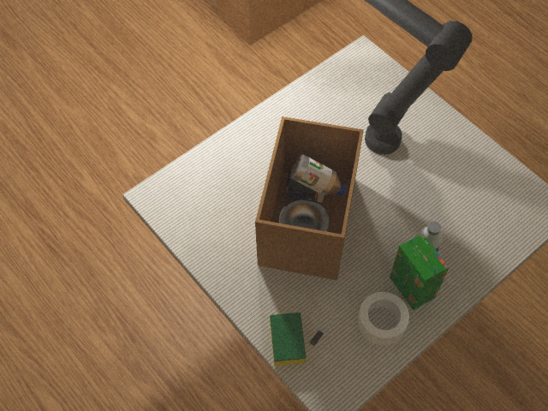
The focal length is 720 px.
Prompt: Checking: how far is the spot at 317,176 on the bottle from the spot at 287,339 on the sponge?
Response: Approximately 0.39 m.

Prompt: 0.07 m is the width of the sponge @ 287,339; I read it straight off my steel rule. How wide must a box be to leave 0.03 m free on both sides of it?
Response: It works out to 0.13 m.

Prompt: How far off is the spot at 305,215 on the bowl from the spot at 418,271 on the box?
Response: Straight line: 0.36 m.

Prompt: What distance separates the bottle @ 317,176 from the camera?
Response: 1.66 m from the camera.

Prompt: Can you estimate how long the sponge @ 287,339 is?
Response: 0.11 m end to end.

